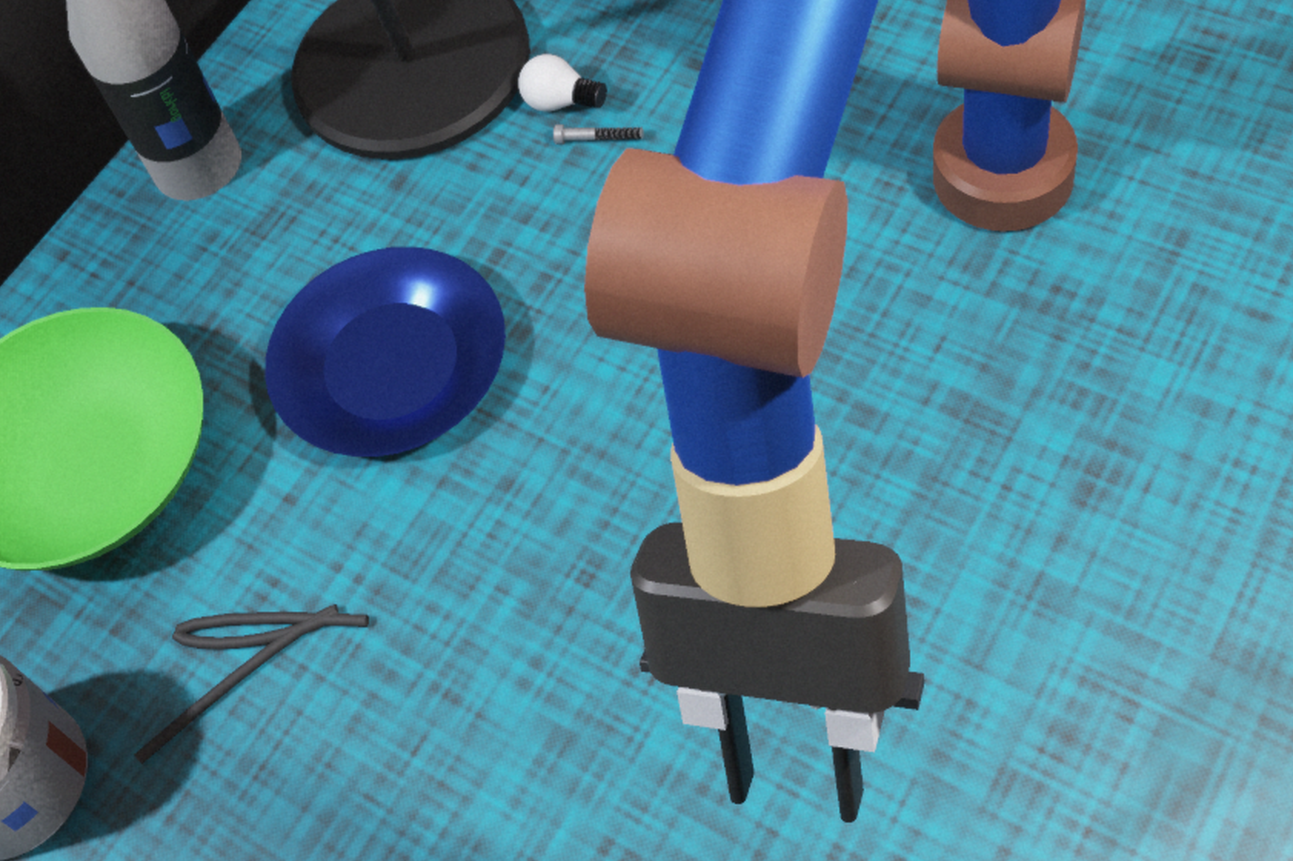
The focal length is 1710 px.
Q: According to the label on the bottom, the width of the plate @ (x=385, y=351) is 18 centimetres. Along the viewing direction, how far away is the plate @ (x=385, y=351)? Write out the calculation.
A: Physical size ≈ 18.0 cm (given)
Edge pixels: (273, 407), (495, 296)
Size in pixels = √((495 - 273)² + (407 - 296)²) = 248 px
Distance from the camera = focal length × physical size / size in pixels = 1710 × 18.0 / 248 = 124.1 cm
